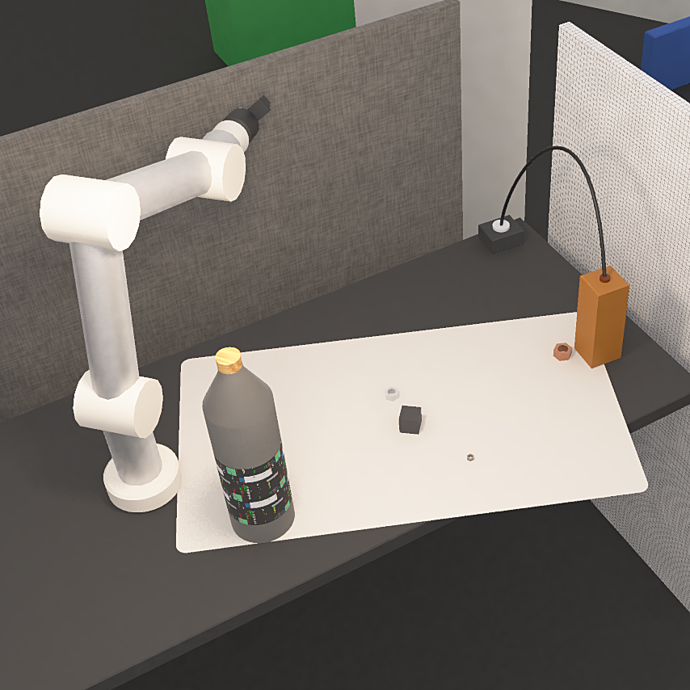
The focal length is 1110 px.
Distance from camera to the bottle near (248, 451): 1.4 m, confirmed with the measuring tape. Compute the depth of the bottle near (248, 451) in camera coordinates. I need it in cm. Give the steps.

Depth = 140.0 cm (from the question)
So the depth is 140.0 cm.
